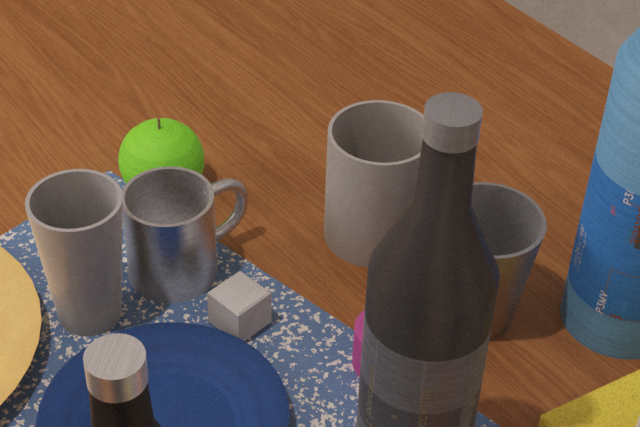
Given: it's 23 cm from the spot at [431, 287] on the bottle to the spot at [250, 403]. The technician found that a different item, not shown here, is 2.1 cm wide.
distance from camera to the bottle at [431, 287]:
66.3 cm
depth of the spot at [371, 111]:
95.7 cm
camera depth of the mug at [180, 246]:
89.1 cm
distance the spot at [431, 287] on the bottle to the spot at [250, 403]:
23 cm
